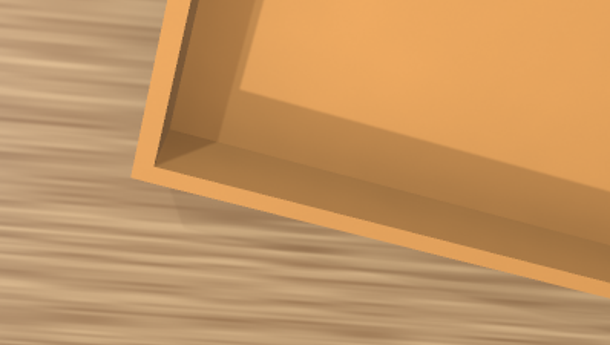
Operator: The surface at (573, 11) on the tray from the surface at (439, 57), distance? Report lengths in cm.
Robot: 3.7 cm
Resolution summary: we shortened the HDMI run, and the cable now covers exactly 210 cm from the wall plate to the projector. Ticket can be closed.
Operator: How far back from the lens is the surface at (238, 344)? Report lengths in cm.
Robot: 25.6 cm
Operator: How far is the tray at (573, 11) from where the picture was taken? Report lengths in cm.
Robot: 18.6 cm
